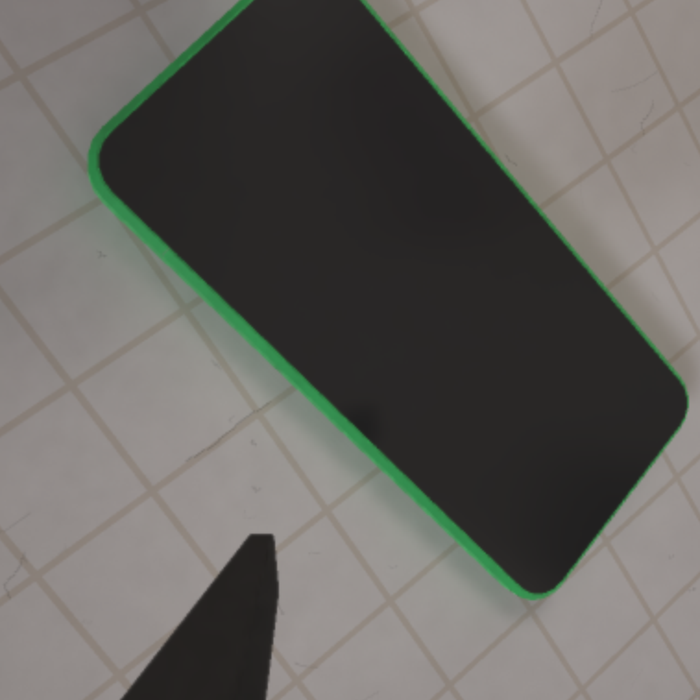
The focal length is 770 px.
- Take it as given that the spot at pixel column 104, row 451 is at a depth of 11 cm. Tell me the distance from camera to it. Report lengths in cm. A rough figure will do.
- 11 cm
